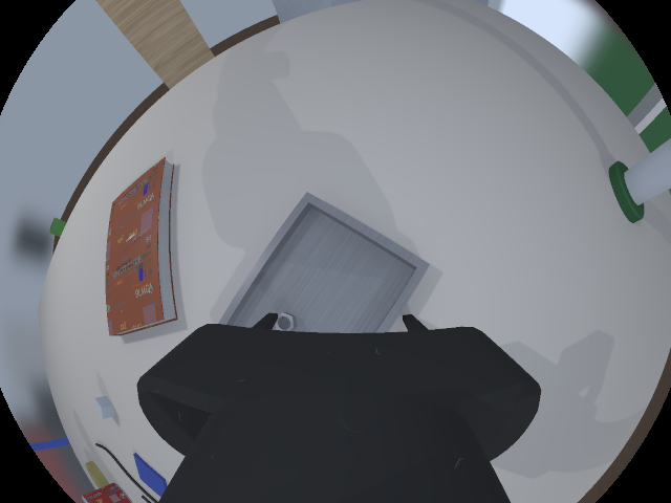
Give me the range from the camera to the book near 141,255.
16.7 centimetres
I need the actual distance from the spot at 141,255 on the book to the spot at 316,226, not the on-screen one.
18.3 centimetres
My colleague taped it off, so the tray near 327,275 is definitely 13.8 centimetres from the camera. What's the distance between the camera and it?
13.8 centimetres
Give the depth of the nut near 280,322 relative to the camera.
13.3 centimetres
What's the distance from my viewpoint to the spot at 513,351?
10.9 centimetres
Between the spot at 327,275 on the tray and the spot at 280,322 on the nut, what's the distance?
4.2 centimetres
